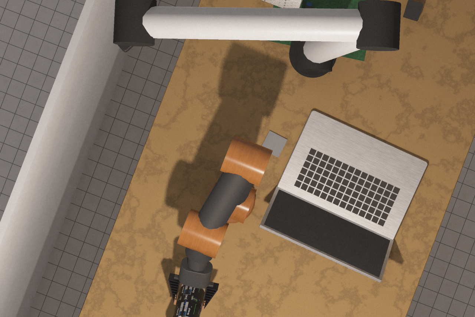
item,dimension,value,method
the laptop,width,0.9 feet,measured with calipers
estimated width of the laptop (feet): 0.9
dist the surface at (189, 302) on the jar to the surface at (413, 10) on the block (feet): 2.6
